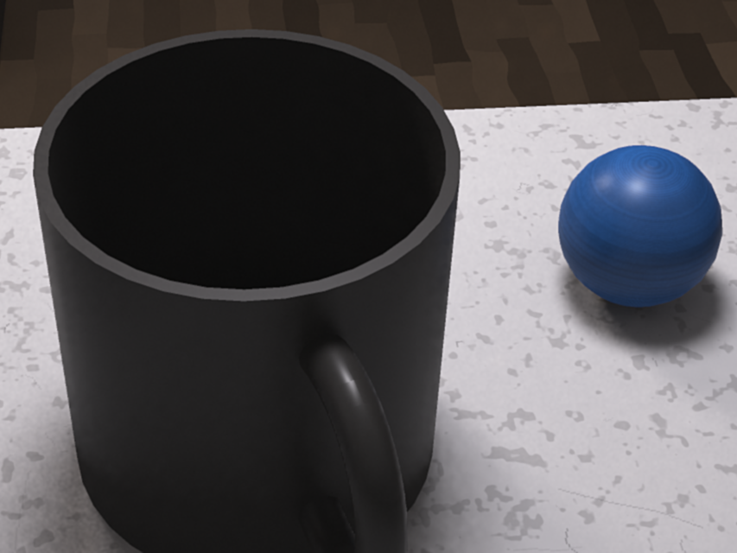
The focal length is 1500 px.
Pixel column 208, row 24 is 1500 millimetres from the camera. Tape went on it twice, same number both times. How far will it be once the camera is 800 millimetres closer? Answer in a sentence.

That comes to 700 millimetres.

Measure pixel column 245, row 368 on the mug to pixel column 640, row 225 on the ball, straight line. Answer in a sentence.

I get 98 millimetres.

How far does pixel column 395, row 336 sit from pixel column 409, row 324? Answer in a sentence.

I get 3 millimetres.

